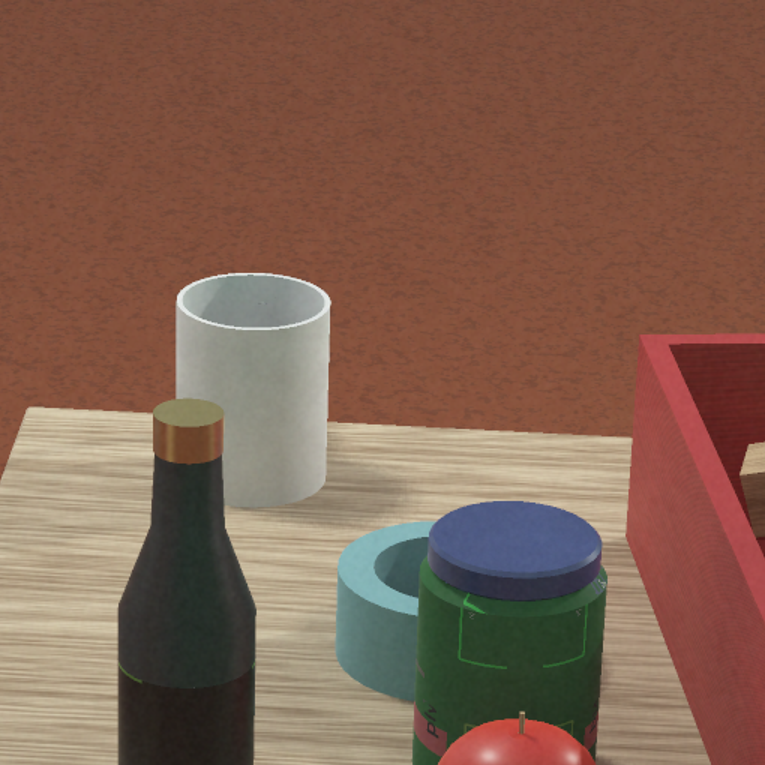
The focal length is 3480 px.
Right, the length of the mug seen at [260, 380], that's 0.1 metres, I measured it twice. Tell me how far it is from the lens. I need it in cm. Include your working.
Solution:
Actual size ≈ 10.0 cm (your figure)
Edge pixels: (252, 273), (252, 506)
Apparent size = 506 − 273 = 233 px
Depth = focal length × actual size / apparent size = 3480 × 10.0 / 233 = 149.4 cm
